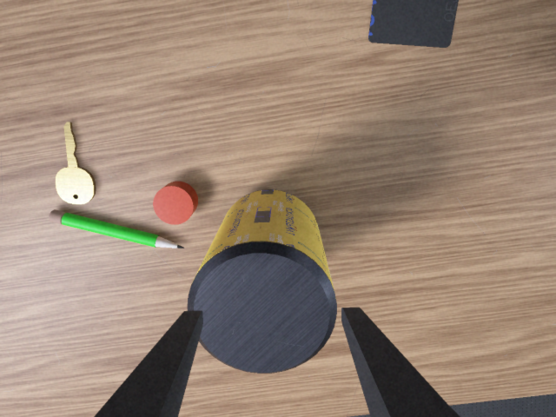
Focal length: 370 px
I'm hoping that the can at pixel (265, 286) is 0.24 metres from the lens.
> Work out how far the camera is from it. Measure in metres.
0.175 metres
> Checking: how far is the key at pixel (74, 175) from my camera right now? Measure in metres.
0.271 metres
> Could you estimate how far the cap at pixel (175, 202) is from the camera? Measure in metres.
0.262 metres
